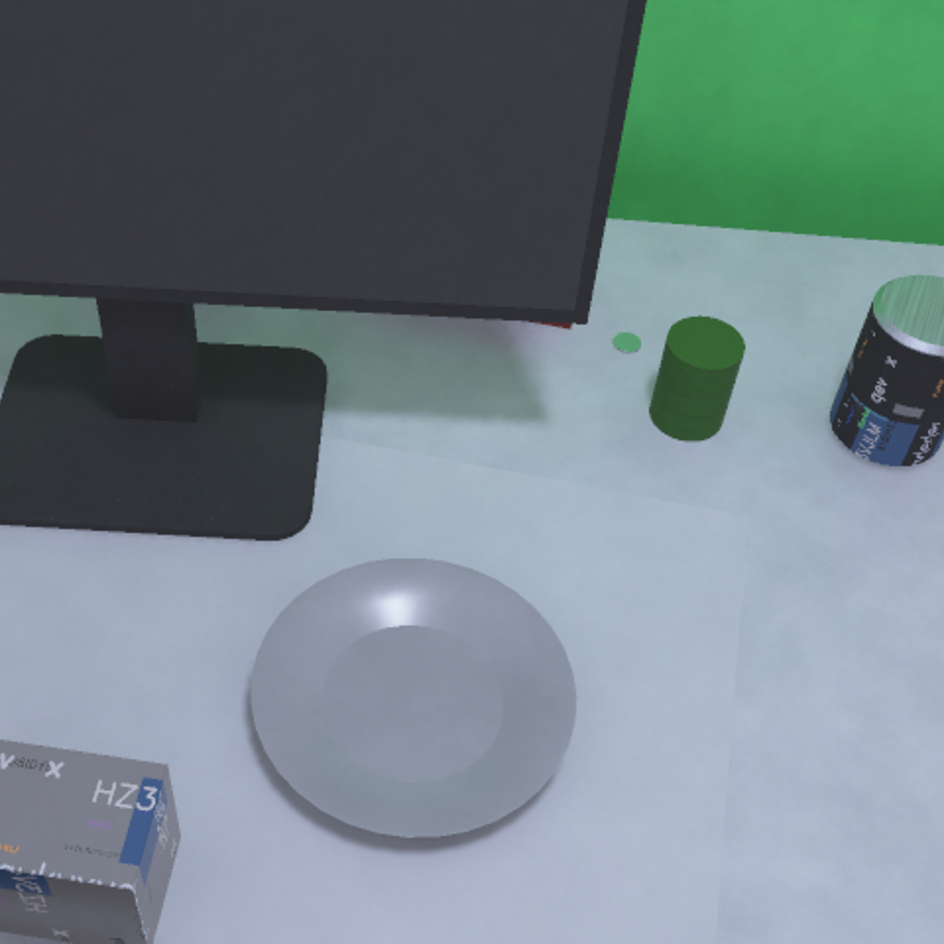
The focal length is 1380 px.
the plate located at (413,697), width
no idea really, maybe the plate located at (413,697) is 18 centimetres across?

Something like 18.3 centimetres.

